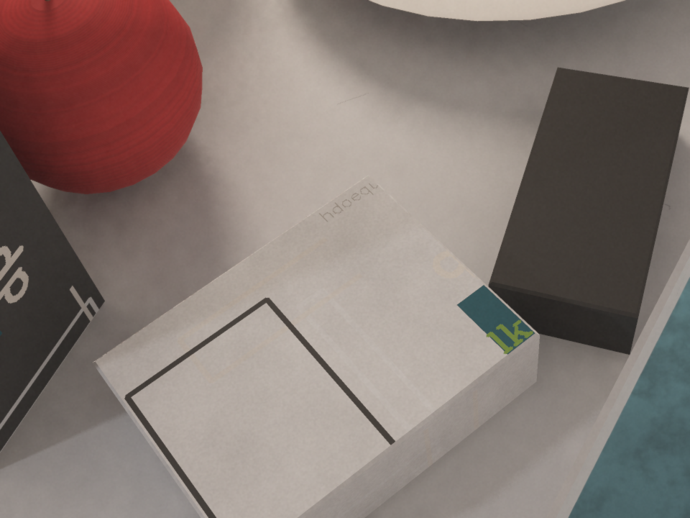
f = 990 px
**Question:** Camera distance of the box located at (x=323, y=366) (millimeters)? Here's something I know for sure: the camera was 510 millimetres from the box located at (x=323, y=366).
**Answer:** Based on your figure, 510 millimetres.

